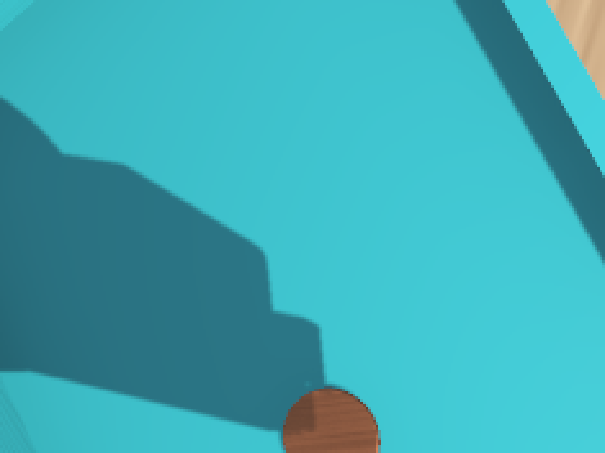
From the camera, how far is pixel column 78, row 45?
About 22.9cm.
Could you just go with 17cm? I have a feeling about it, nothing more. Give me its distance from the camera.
22.9cm, roughly.
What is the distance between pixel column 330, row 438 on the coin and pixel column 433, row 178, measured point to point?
I'd say 6.9cm.
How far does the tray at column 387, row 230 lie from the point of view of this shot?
It's roughly 19.5cm from the lens.
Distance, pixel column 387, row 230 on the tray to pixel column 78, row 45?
~10.1cm
